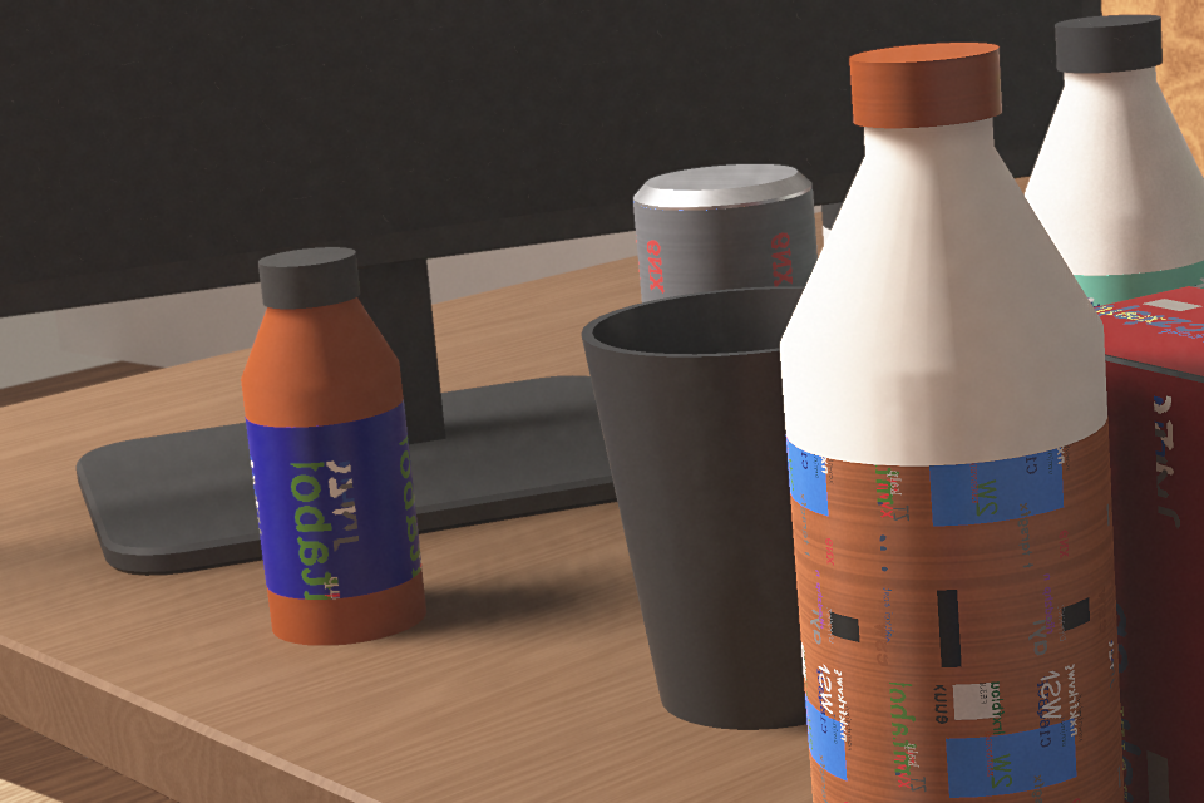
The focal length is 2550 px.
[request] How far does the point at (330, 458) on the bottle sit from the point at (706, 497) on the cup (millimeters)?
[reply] 154
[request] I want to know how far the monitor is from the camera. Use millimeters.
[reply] 948
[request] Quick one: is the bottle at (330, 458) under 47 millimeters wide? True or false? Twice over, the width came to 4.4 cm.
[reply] true
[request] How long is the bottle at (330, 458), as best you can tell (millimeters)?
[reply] 111
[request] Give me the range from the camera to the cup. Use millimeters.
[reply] 604
